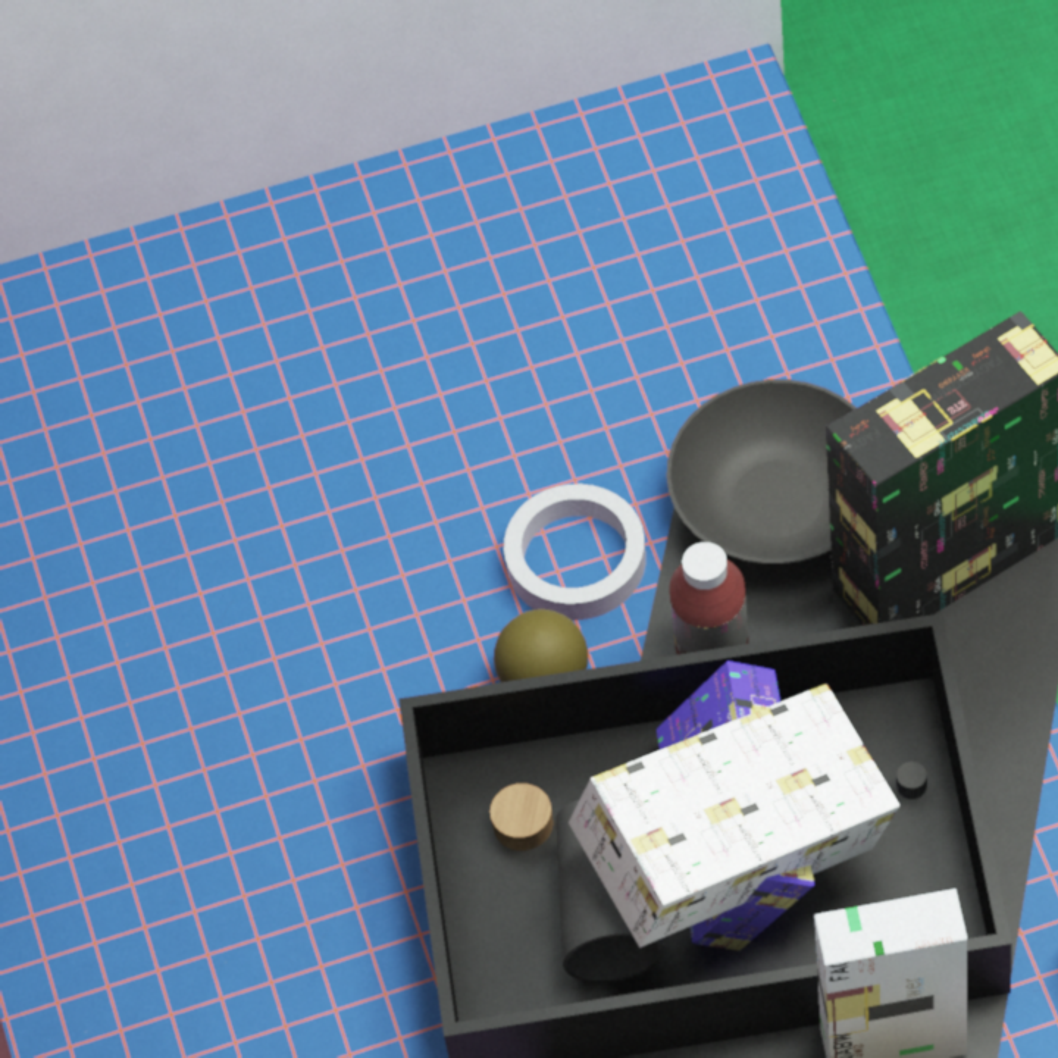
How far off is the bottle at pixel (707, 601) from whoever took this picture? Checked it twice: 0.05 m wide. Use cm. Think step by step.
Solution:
Physical size = 5.0 cm (given)
Edge pixels: (670, 600), (744, 593)
Size in pixels = √((744 - 670)² + (600 - 593)²) = 74 px
Focal length ≈ 4500 px
Distance from the camera = focal length × physical size / size in pixels = 4500 × 5.0 / 74 = 304.1 cm
